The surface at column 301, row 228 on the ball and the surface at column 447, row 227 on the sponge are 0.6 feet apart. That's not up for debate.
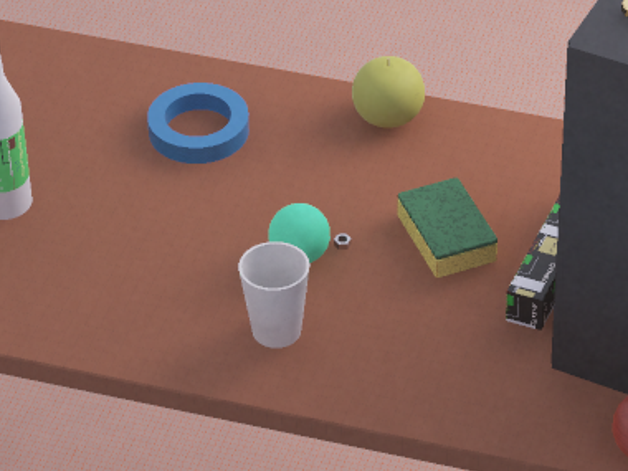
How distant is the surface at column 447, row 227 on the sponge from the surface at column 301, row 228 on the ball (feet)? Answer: 0.6 feet
